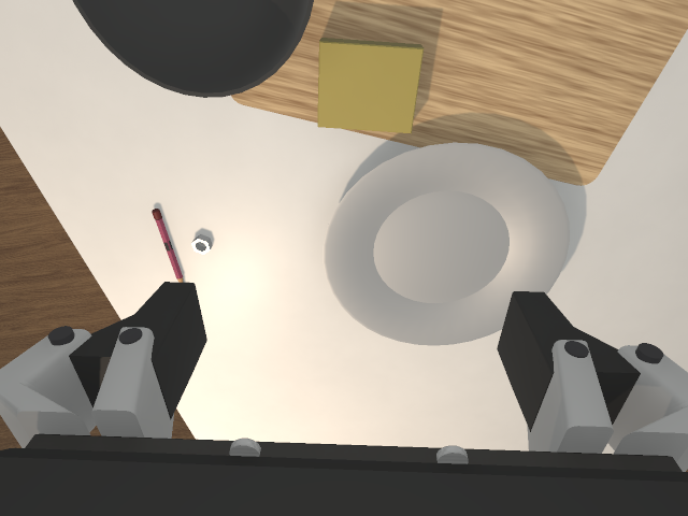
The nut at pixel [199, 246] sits 41.5 centimetres from the camera.
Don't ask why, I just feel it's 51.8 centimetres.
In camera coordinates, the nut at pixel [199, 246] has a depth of 41.5 centimetres.
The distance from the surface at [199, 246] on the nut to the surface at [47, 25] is 20.6 centimetres.
